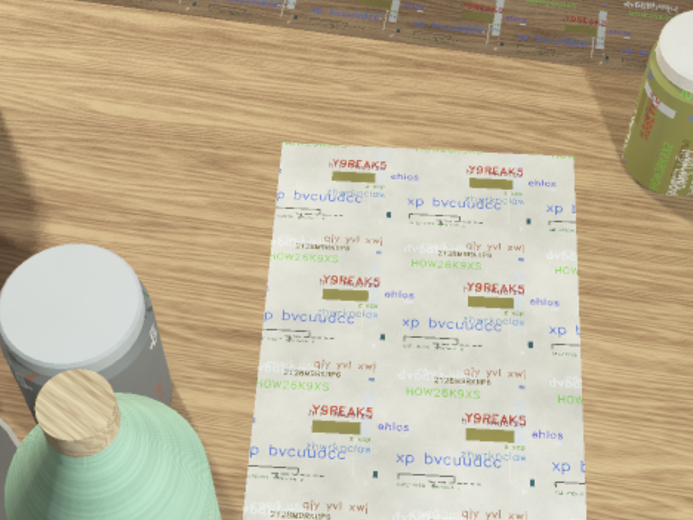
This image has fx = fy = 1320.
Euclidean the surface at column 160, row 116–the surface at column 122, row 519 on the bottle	49 cm.
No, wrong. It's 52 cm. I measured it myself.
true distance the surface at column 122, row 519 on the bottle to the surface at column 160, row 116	52 cm.
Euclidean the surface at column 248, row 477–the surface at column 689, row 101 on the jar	39 cm.
